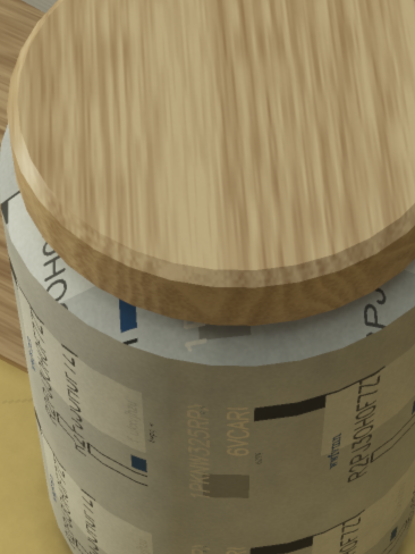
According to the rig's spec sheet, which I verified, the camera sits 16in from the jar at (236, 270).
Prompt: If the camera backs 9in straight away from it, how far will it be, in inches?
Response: 25in

